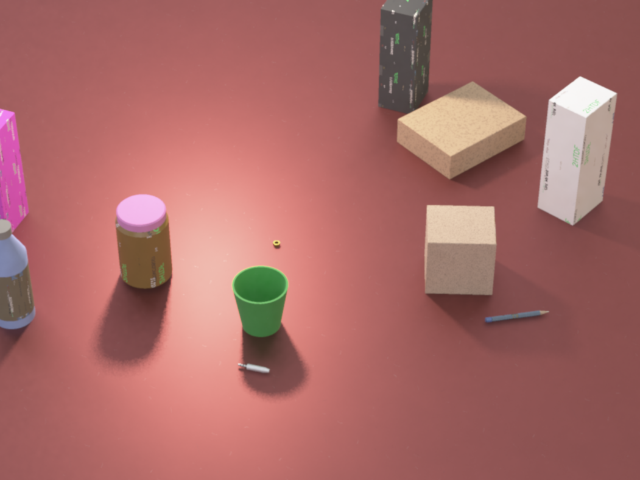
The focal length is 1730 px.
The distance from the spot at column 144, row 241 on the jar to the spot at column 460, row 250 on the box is 0.45 m.
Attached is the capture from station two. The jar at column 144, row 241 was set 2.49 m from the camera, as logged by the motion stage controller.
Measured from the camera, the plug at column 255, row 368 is 2.42 m away.
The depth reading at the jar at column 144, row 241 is 2.49 m.
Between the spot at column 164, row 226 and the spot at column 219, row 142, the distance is 0.36 m.
